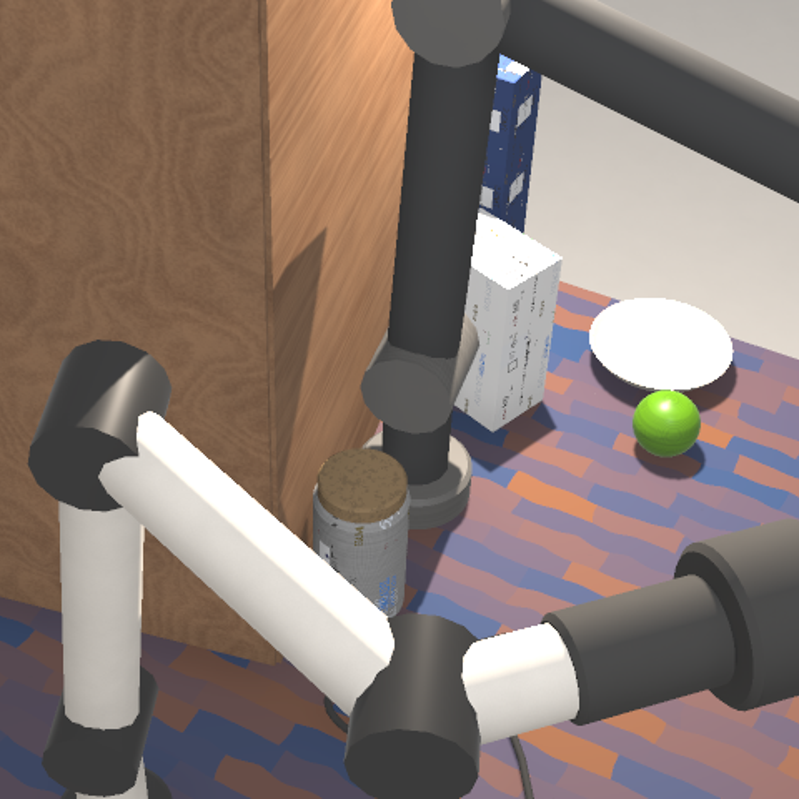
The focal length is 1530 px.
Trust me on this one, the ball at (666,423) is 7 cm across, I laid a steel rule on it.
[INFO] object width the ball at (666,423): 7 cm
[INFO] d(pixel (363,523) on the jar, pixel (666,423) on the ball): 41 cm
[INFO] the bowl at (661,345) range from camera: 180 cm
